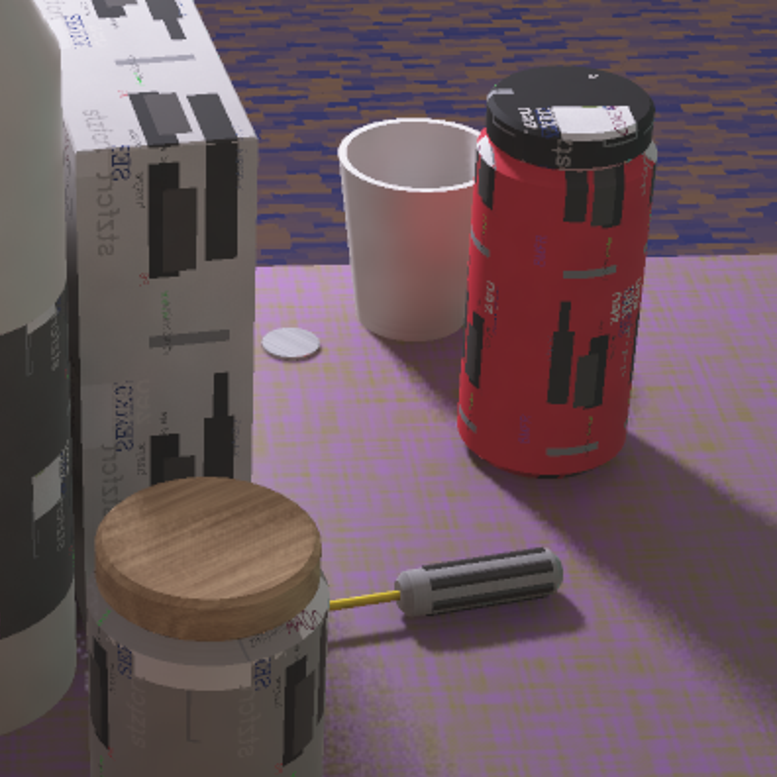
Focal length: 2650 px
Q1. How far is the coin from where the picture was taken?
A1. Approximately 111cm.

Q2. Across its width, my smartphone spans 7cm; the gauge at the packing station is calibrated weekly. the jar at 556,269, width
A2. Approximately 6cm.

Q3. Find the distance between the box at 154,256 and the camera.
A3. Approximately 86cm.

